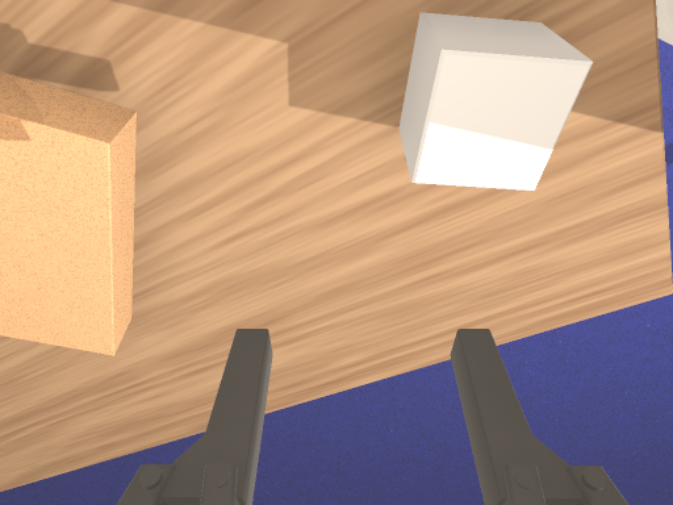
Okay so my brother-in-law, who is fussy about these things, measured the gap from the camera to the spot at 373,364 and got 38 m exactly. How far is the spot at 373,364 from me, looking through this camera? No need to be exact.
About 38 cm, going by the photo. Is 38 m a typo?

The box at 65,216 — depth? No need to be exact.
approx. 22 cm

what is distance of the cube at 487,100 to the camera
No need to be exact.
approx. 16 cm

